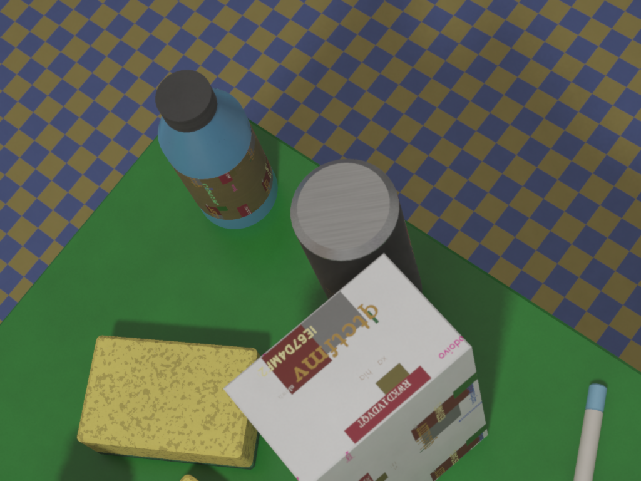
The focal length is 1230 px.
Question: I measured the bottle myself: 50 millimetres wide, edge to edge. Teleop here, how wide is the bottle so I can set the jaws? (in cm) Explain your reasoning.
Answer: Actual size ≈ 5.0 cm (your figure)
Answer: 5.0 cm
